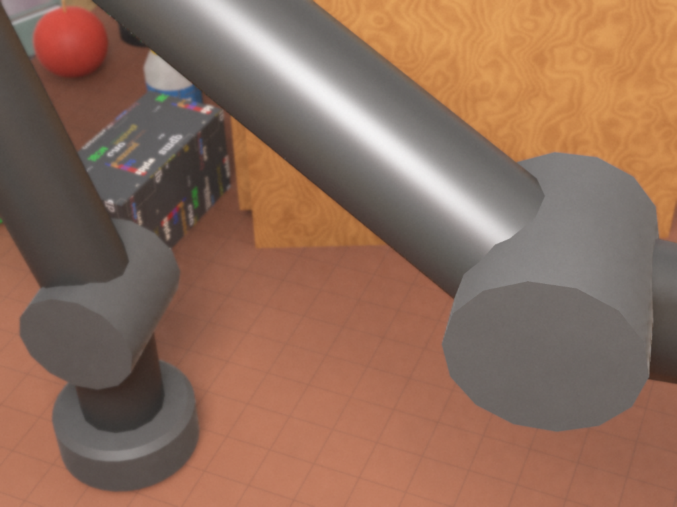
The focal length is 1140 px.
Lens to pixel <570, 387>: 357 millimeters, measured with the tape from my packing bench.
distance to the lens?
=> 357 millimeters
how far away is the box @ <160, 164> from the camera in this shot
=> approximately 789 millimeters
